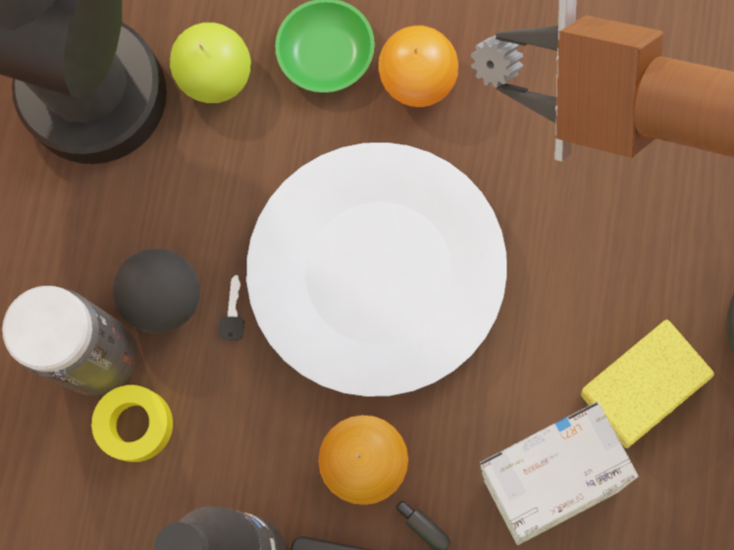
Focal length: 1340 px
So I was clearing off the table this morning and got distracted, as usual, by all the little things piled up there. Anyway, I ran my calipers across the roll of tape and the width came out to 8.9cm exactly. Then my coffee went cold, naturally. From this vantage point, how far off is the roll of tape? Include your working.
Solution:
Real size ≈ 8.9 cm (your figure)
Opposite edges: (96, 406), (167, 441)
Apparent size = √((167 − 96)² + (441 − 406)²) = 79 px
Depth = focal length × real size ÷ apparent size = 1340 × 8.9 ÷ 79 = 151.0 cm
